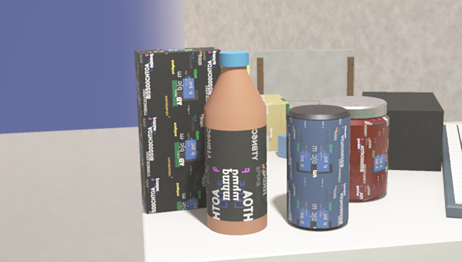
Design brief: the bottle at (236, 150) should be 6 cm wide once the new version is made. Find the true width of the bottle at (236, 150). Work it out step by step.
Distance ≈ 67.1 cm
Edges: (205, 143), (266, 142)
Size in pixels = √((266 - 205)² + (143 - 142)²) = 61 px
Focal length ≈ 660 px
Real size = distance · size in pixels / focal length = 67.1 · 61 / 660 = 6.2 cm
